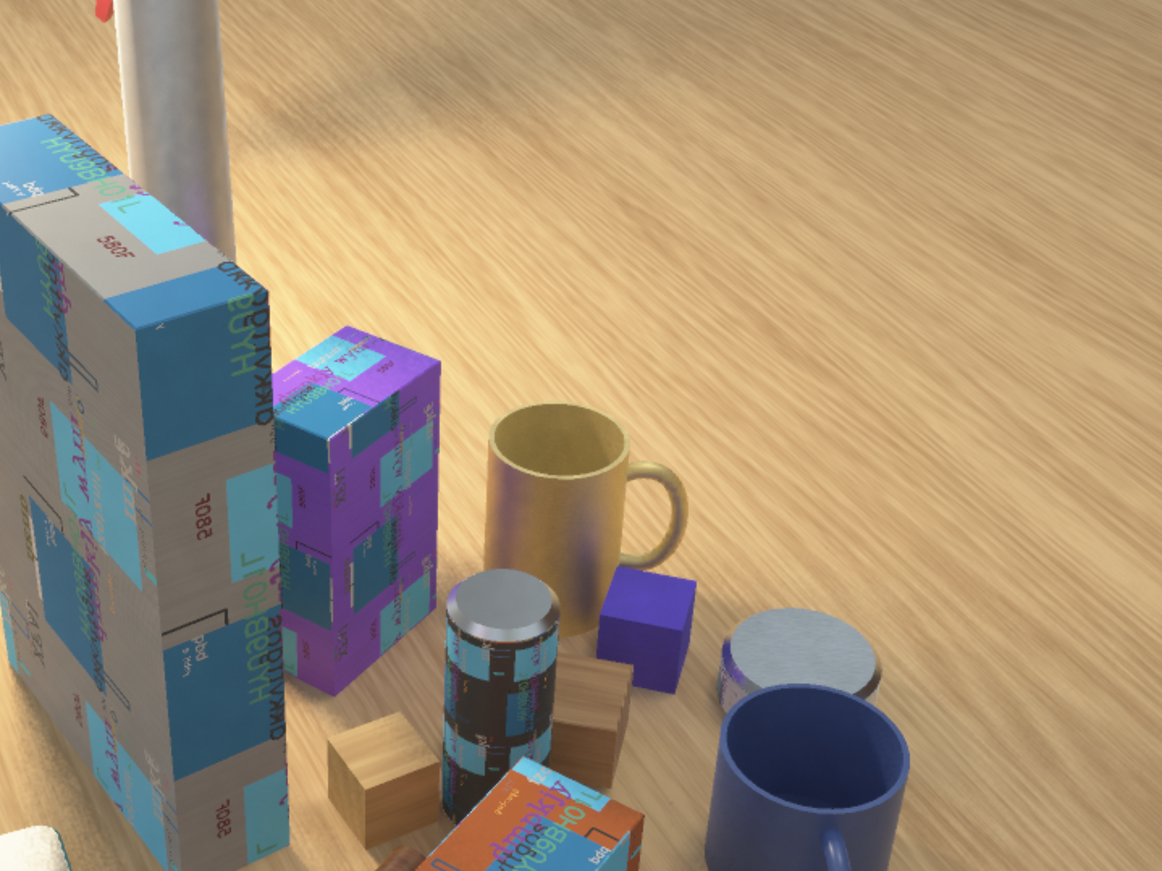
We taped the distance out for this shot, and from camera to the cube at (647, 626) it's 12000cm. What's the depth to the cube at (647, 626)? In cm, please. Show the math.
12000cm can't be right, so I'll go by the picture.
True size ≈ 4.8 cm
Edge pixels: (600, 621), (689, 638)
Size in the image = √((689 − 600)² + (638 − 621)²) = 91 px
Focal length ≈ 1820 px
Distance from the camera = focal length × true size / size in the image = 1820 × 4.8 / 91 = 96.0 cm
